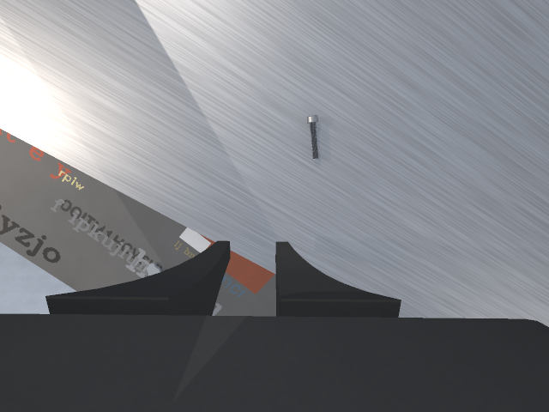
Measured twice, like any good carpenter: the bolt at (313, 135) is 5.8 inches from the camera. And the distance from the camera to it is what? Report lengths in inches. 5.8 inches
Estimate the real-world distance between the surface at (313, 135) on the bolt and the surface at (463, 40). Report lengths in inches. ~4.1 inches
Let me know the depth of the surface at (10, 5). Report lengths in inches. ~5.3 inches
